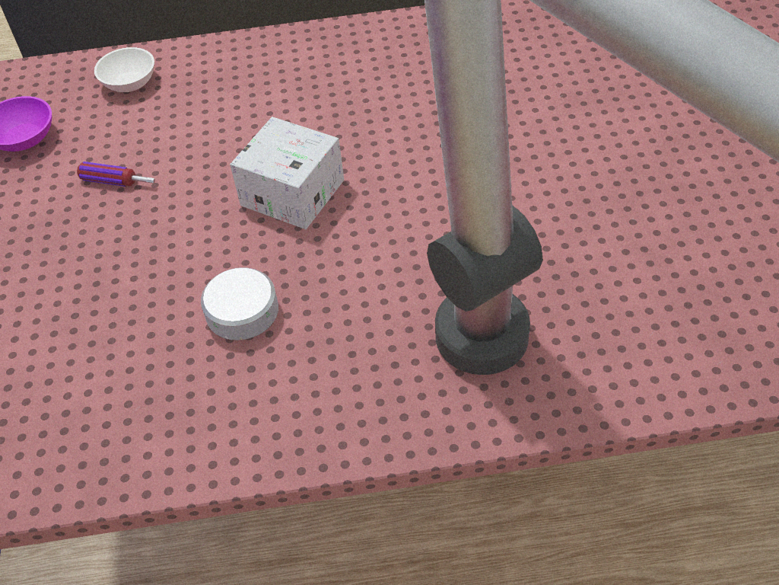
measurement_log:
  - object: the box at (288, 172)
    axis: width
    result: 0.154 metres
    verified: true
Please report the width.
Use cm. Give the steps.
True span: about 15.4 cm, as given
There's nothing to calculate: the width is 15.4 cm.
